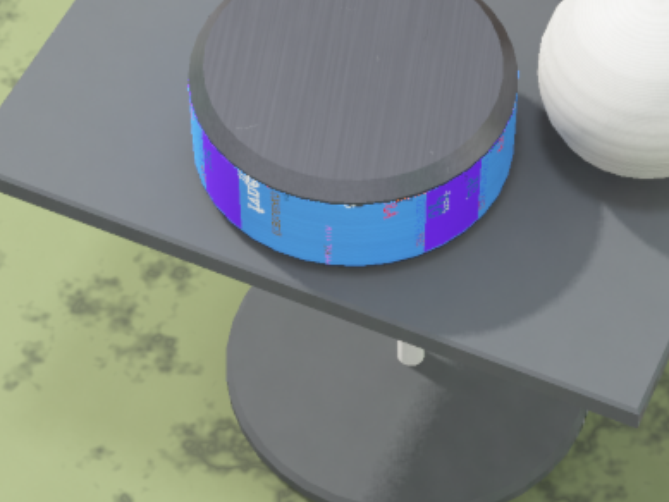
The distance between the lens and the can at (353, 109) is 64cm.
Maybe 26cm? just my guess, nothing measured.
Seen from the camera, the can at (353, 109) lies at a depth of 64cm.
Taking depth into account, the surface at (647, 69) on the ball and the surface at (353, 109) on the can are 7cm apart.
